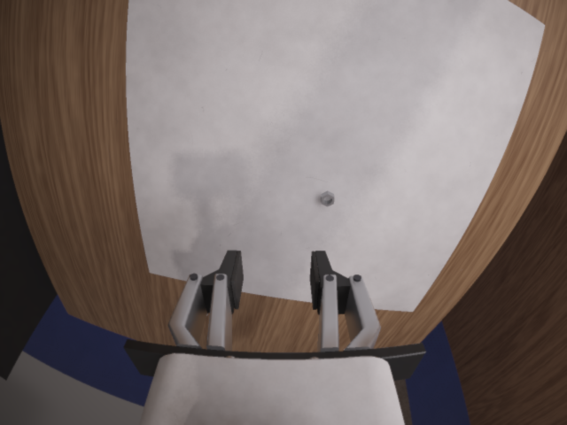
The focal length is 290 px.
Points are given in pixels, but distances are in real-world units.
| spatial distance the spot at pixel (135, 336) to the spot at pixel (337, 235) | 45.6 centimetres. |
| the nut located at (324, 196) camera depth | 27.8 centimetres. |
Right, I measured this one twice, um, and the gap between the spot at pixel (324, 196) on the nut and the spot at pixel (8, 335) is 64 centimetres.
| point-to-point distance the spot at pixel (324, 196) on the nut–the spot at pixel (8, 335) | 64 centimetres. |
